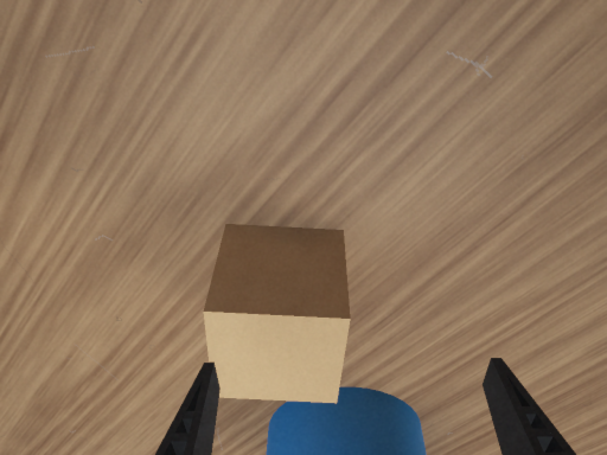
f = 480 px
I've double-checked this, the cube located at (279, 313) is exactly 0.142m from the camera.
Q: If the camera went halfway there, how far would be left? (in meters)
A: 0.071m
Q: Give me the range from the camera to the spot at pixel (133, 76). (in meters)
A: Around 0.143m
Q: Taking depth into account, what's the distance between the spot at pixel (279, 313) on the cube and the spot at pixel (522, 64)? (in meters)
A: Around 0.102m
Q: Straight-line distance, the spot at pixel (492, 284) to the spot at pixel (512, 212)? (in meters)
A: Around 0.036m
